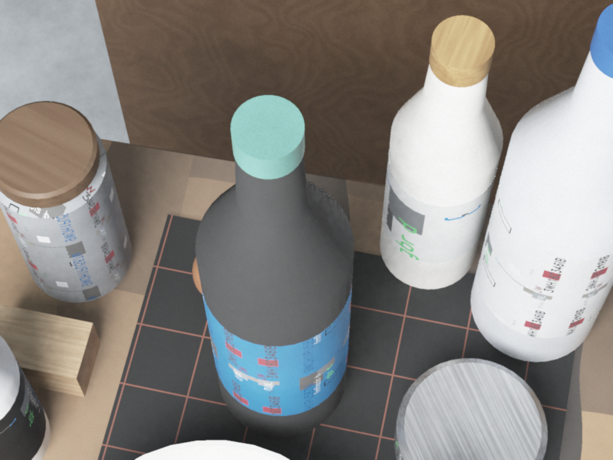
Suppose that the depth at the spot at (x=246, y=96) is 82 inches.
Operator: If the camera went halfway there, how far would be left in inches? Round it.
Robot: 41 inches
